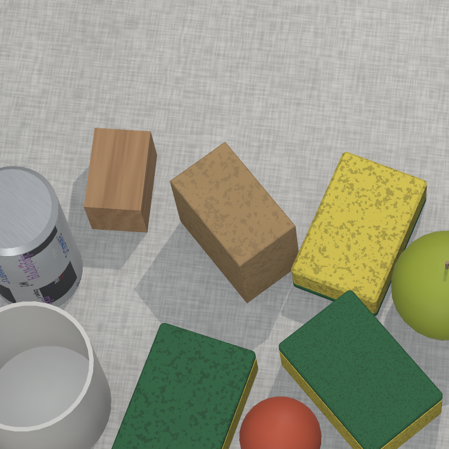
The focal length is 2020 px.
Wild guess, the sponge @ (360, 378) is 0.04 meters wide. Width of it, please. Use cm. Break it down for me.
Depth: about 140.5 cm
Edge pixels: (321, 411), (399, 345)
Span in the image = sqrt((399 - 321)^2 + (411 - 345)^2) = 102 px
Real span = depth * span in the image / focal length = 140.5 * 102 / 2020 = 7.1 cm
